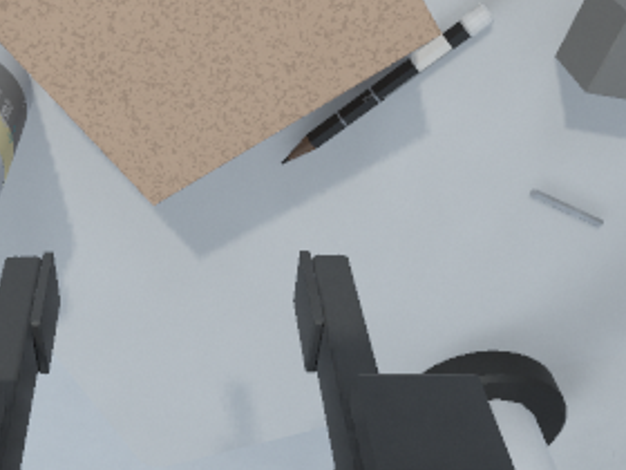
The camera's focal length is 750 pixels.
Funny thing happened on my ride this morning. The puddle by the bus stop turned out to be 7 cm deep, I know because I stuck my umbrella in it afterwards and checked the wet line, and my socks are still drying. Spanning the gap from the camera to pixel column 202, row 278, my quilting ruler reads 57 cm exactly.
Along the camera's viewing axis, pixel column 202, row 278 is 57 cm out.
